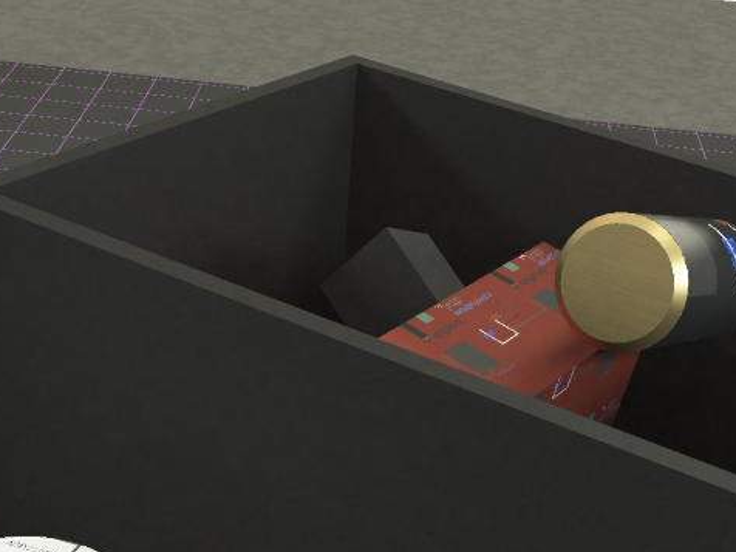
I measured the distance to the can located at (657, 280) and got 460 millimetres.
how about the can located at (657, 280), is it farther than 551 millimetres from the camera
No
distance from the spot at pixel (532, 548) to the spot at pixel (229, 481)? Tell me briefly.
Straight line: 98 millimetres.
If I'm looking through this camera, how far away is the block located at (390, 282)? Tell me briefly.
That's 541 millimetres.
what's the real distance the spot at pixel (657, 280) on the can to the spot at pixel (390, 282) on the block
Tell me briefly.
Straight line: 110 millimetres.
